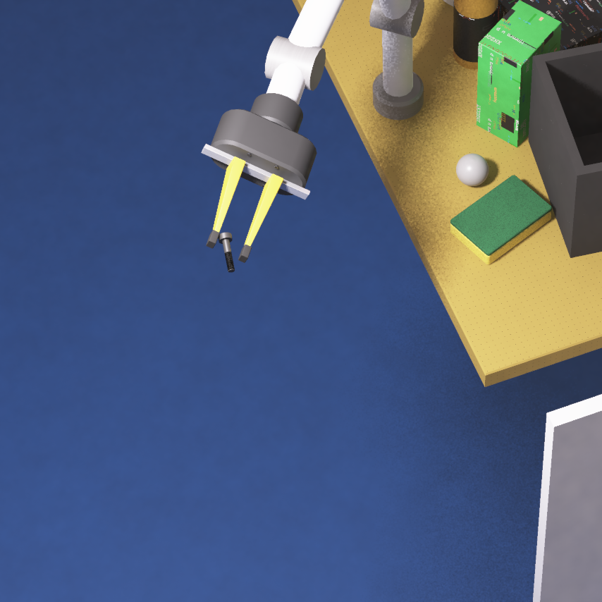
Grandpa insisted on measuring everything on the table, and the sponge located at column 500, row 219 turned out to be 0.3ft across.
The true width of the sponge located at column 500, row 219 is 0.3ft.
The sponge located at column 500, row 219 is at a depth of 11.9ft.
